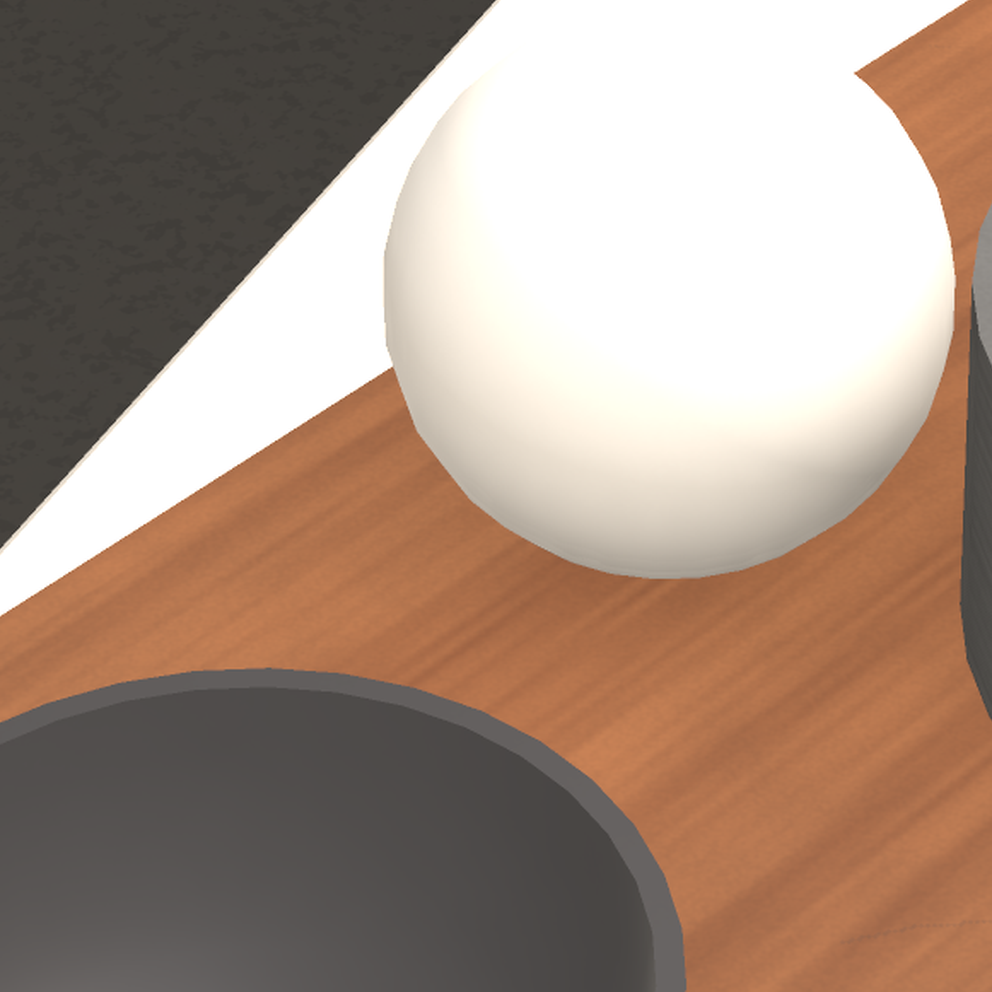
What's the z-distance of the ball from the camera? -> 55 centimeters
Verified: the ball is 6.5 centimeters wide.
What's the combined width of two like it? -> 13 centimeters
